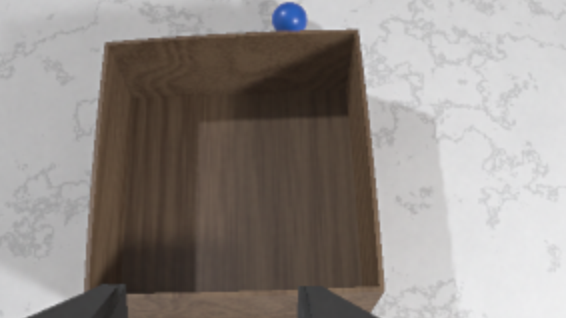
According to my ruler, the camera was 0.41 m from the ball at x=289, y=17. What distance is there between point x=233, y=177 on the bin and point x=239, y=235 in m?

0.04

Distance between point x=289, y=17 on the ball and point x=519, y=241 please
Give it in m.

0.2

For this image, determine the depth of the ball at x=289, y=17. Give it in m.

0.41

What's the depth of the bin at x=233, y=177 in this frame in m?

0.38

